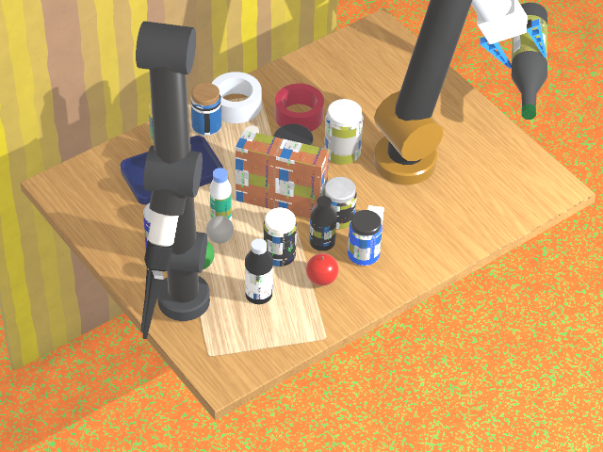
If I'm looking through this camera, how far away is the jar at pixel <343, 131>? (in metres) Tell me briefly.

That's 3.57 metres.

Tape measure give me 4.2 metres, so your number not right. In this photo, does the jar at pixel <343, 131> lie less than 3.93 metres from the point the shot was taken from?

No.

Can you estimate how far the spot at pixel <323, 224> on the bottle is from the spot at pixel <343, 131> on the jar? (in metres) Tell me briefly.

0.29 metres

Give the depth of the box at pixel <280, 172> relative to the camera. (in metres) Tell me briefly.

It's 4.08 metres away.

